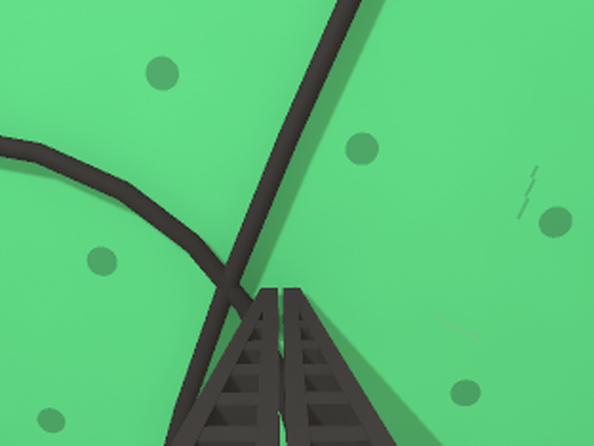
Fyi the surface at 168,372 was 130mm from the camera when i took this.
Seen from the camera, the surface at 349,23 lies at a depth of 104mm.
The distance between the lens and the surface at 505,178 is 117mm.
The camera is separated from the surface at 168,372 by 130mm.
